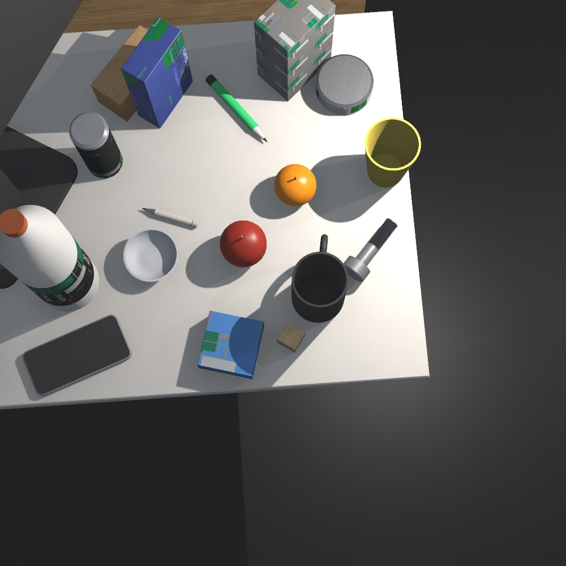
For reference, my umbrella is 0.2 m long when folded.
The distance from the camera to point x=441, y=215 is 2.4 m.
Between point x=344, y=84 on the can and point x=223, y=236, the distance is 0.3 m.
